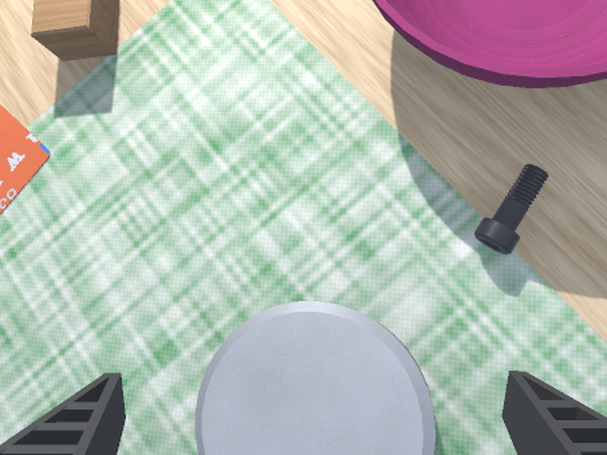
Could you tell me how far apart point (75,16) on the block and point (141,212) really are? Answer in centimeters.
~9.4 cm
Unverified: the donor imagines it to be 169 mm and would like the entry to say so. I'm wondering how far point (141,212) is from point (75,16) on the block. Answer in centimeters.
~9.4 cm
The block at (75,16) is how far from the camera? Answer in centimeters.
~27.4 cm
